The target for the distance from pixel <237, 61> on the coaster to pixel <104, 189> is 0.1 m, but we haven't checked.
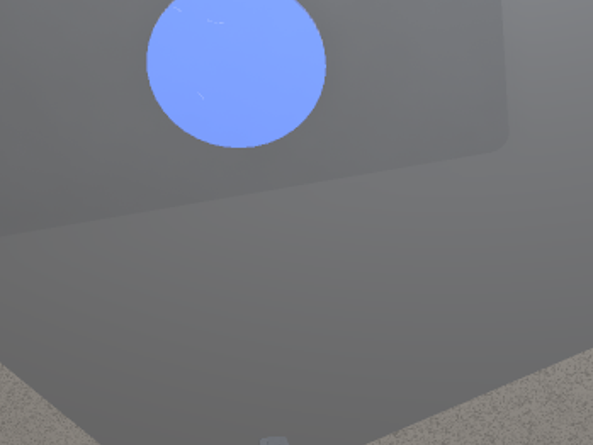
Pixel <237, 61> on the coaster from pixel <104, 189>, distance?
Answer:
About 0.118 m
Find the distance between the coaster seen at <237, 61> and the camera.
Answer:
About 0.392 m
